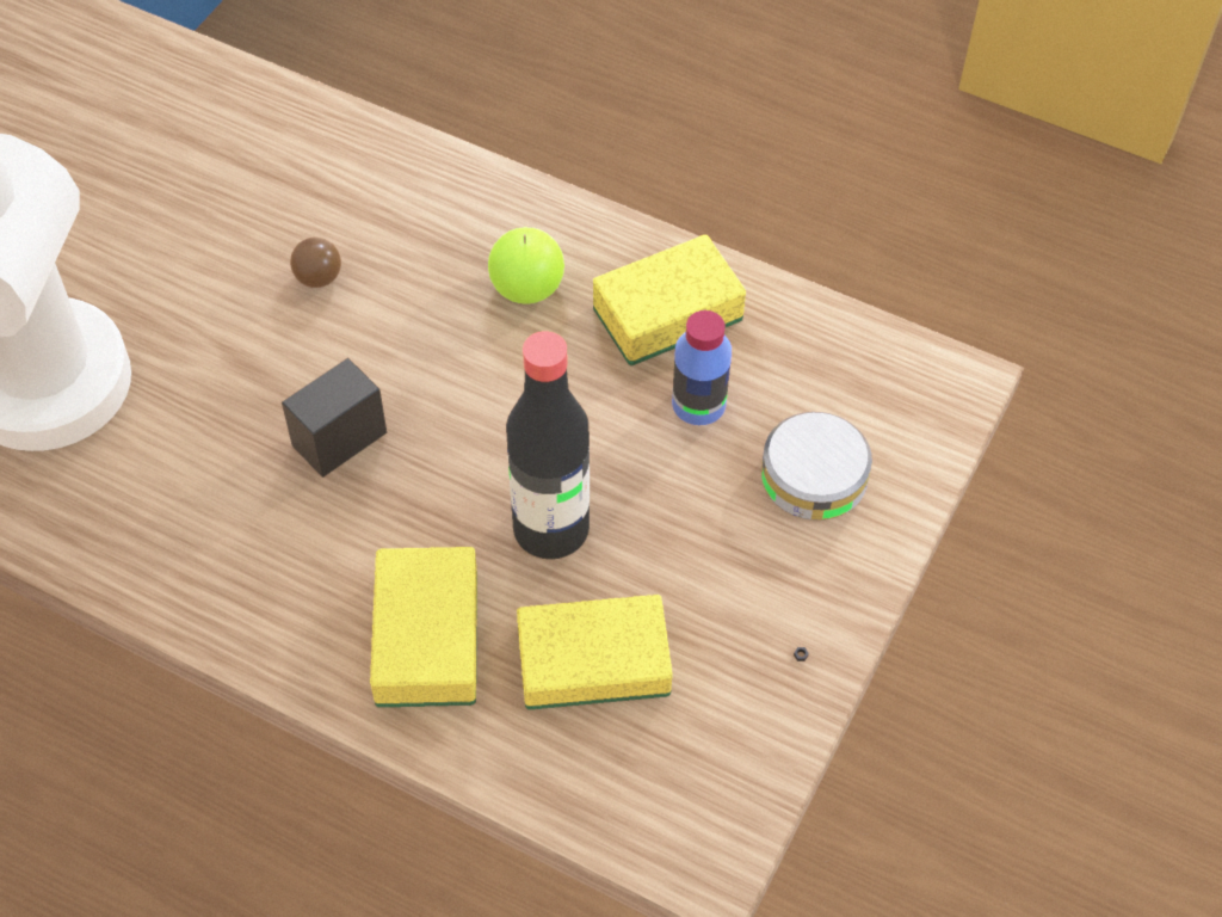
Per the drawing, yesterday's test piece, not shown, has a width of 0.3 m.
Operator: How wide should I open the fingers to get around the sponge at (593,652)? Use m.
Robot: 0.08
